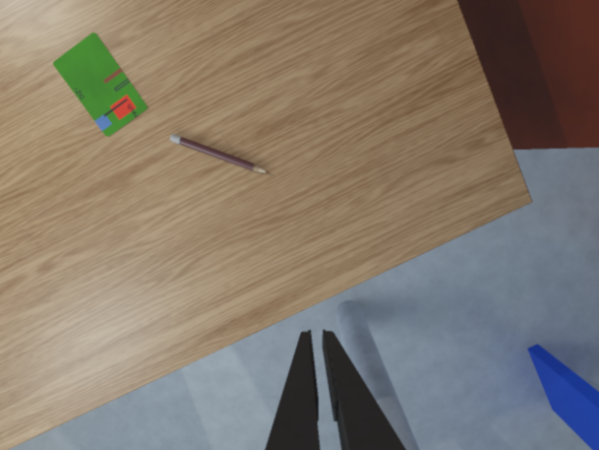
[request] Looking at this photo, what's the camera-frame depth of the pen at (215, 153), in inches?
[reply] 14.2 in
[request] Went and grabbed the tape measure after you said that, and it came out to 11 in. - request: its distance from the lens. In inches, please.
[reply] 11 in
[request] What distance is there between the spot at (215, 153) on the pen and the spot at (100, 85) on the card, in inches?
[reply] 4 in
